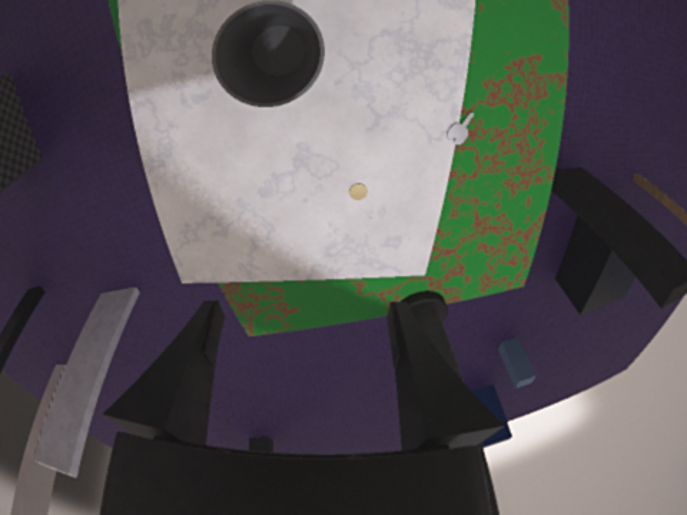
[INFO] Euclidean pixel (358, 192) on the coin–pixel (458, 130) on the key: 5.4 in
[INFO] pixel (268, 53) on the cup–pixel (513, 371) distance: 92 in
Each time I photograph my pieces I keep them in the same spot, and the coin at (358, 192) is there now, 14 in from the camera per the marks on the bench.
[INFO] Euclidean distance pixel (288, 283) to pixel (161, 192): 8.4 in
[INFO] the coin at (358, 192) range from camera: 14 in
